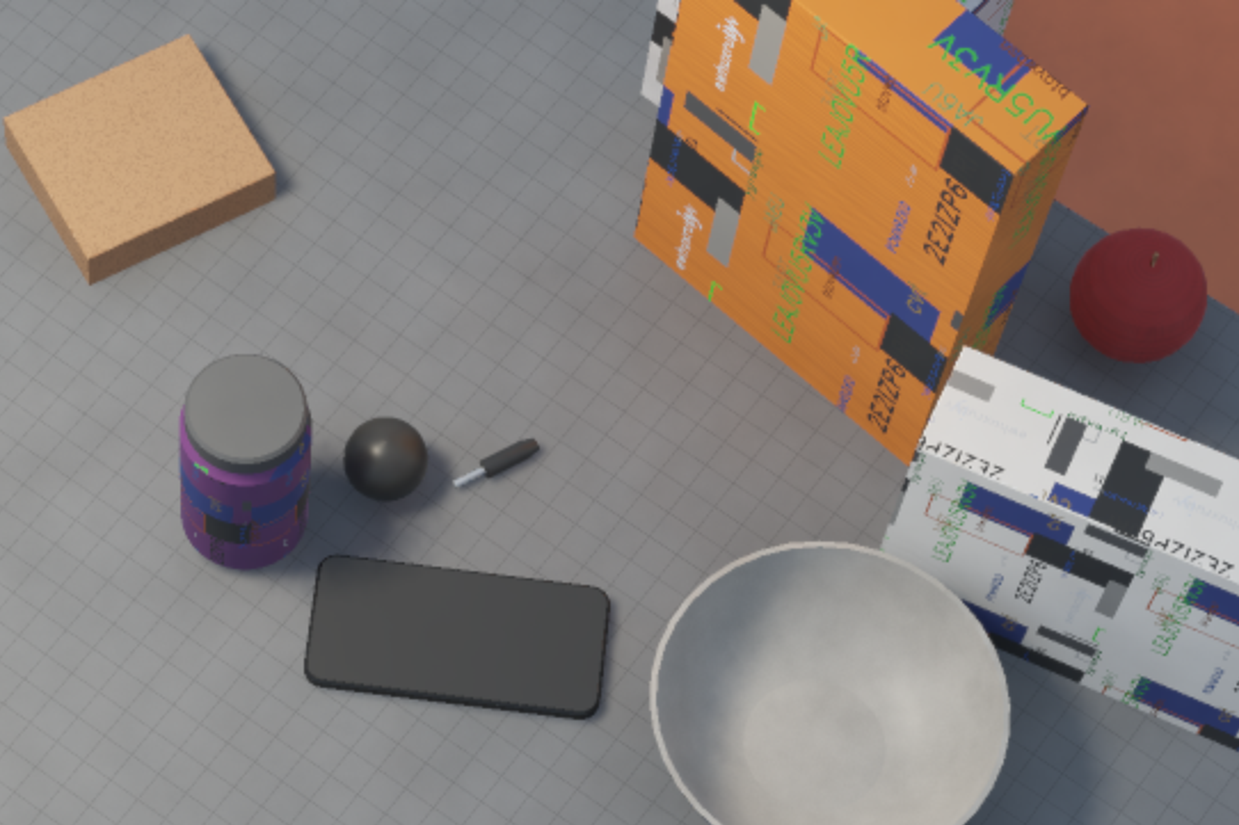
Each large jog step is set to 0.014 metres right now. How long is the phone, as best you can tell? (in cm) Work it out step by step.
Distance ≈ 192.4 cm
Opposite edges: (311, 618), (604, 655)
Span in the image = √((604 - 311)² + (655 - 618)²) = 295 px
Focal length ≈ 3870 px
Actual span = distance × span in the image / focal length = 192.4 × 295 / 3870 = 14.7 cm
